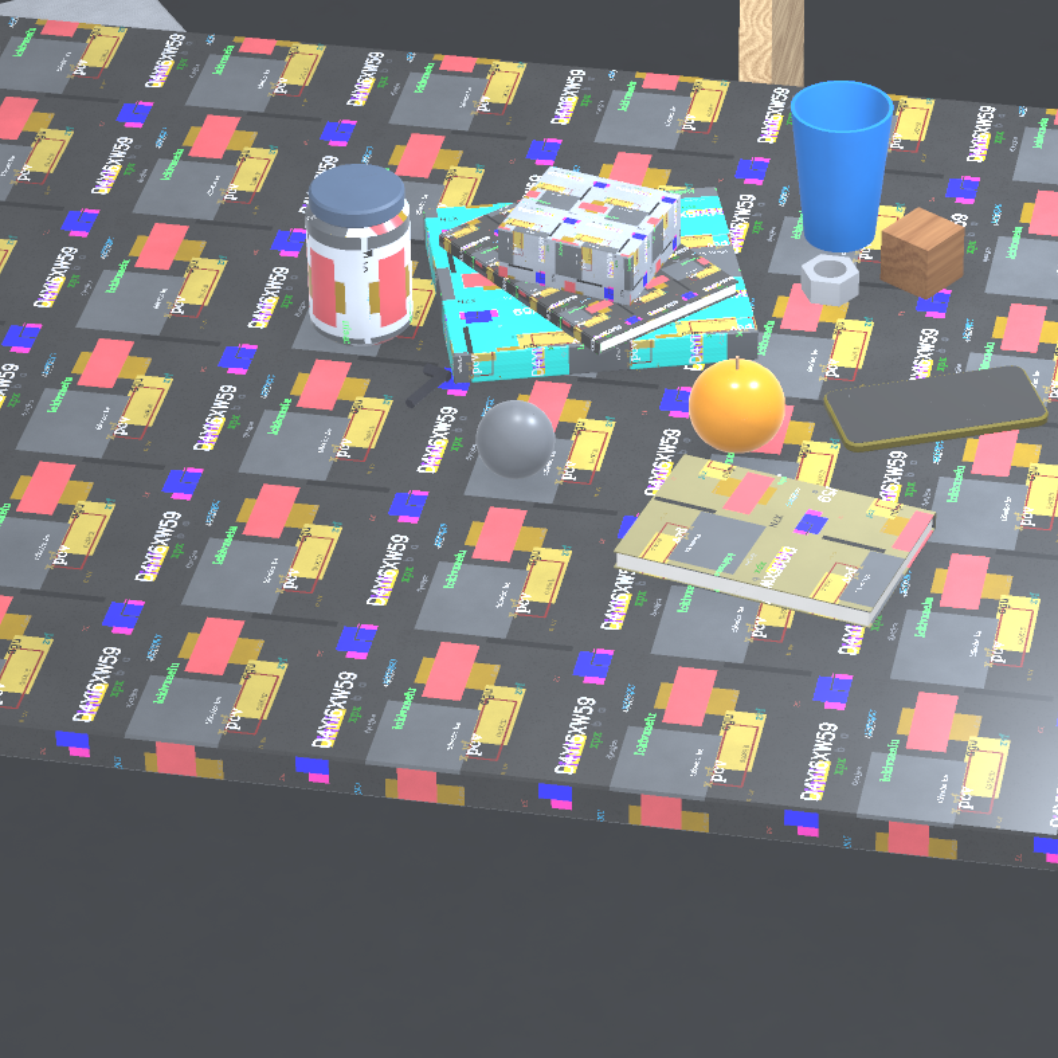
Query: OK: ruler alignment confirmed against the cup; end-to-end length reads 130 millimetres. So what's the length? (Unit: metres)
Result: It's 0.13 metres long.
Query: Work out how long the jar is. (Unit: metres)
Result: It's 0.13 metres long.
